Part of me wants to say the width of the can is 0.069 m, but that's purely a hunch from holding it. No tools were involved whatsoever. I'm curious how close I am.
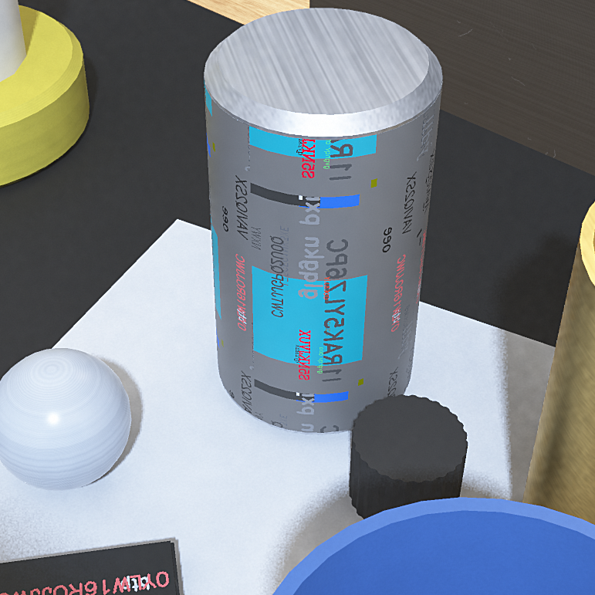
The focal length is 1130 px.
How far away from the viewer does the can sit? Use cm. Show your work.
Real size ≈ 6.3 cm
Opposite edges: (211, 221), (427, 221)
Size in pixels = 427 - 211 = 216 px
Depth = focal length × real size / size in pixels = 1130 × 6.3 / 216 = 33.0 cm
